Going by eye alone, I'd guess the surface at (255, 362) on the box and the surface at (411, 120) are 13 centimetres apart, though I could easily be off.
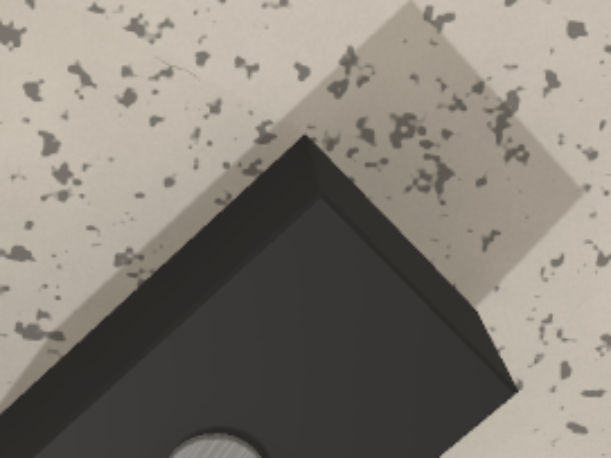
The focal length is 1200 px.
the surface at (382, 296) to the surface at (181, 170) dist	5 centimetres
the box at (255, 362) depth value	20 centimetres
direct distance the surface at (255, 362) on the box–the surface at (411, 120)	6 centimetres
